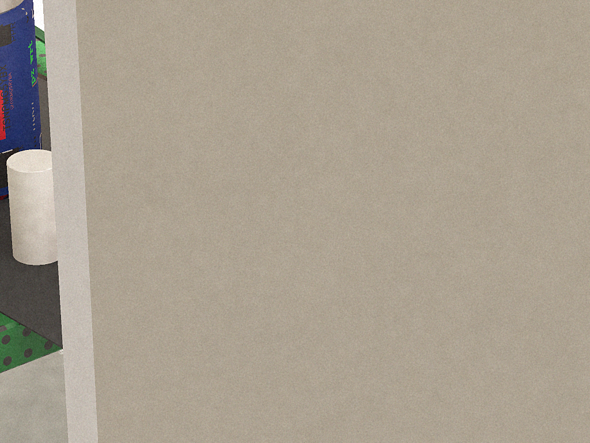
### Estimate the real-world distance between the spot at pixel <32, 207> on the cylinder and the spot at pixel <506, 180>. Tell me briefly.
Around 0.421 meters, point to point.

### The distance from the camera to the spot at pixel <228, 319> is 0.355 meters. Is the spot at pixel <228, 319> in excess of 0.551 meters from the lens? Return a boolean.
False

